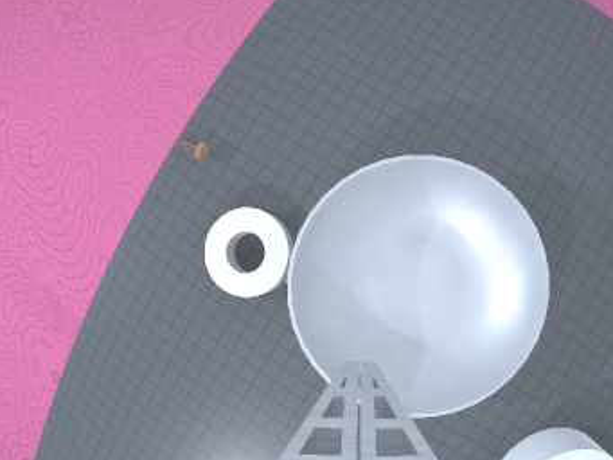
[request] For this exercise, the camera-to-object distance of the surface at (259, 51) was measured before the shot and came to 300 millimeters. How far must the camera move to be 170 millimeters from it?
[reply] 130 millimeters
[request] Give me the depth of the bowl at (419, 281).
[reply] 265 millimeters
